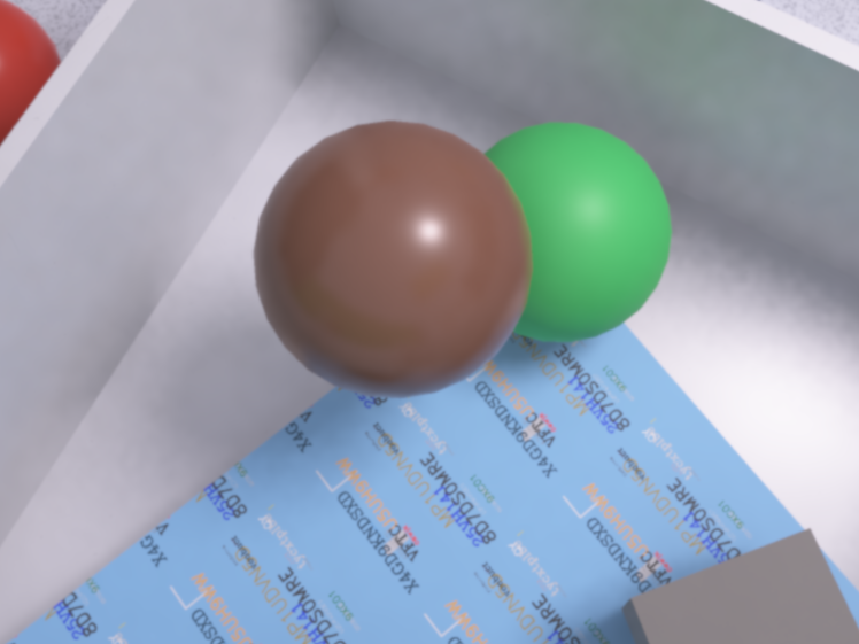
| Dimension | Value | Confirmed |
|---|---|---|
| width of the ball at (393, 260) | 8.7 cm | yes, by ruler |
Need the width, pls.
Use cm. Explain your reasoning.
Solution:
Physical size = 8.7 cm (from the question)
No estimate is needed, so the answer is 8.7 cm.
